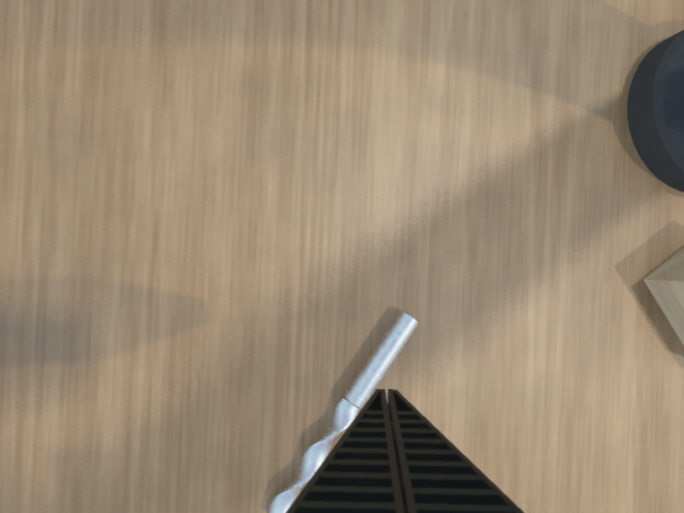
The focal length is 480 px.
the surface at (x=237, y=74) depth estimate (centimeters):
22.3
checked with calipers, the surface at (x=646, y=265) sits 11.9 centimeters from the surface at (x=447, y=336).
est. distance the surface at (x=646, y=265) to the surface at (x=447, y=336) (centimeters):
11.9
